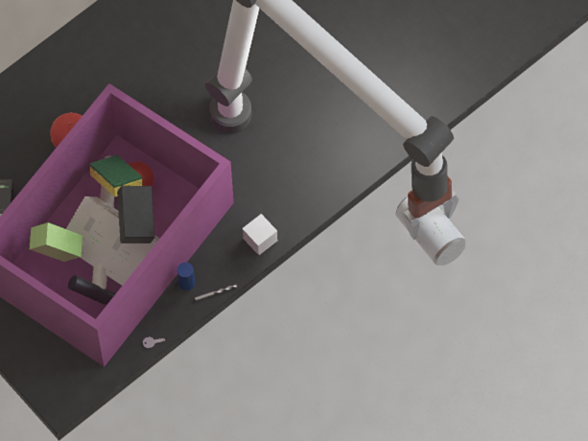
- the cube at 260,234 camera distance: 5.4 m.
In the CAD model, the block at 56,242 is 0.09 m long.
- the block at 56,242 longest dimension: 0.09 m.
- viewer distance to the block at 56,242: 5.21 m.
